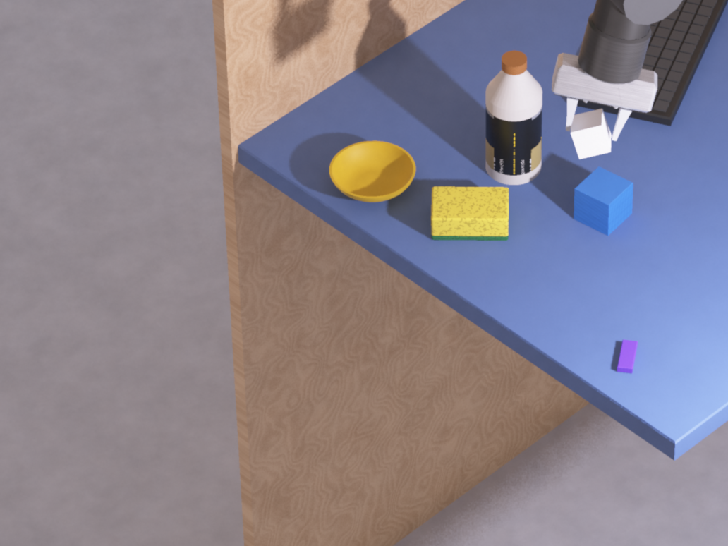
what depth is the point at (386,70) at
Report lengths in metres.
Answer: Roughly 4.94 meters
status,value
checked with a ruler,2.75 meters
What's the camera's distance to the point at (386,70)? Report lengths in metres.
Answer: 2.75 meters
